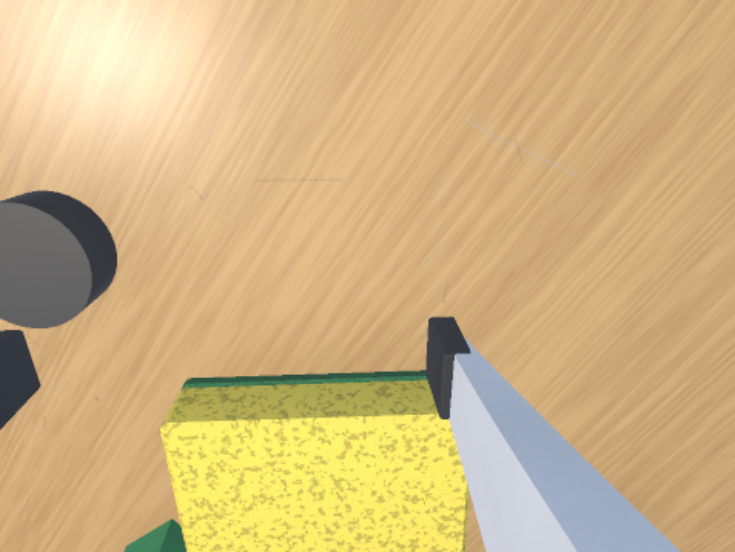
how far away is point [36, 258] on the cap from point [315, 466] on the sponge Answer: Measured in 3D, the distance from point [315, 466] on the sponge to point [36, 258] on the cap is 11.9 cm.
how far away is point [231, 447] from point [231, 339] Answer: The 3D distance between point [231, 339] and point [231, 447] comes to 4.1 cm.
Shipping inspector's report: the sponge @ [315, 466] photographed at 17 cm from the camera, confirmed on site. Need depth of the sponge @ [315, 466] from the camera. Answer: The range from the camera to the sponge @ [315, 466] is 17 cm.
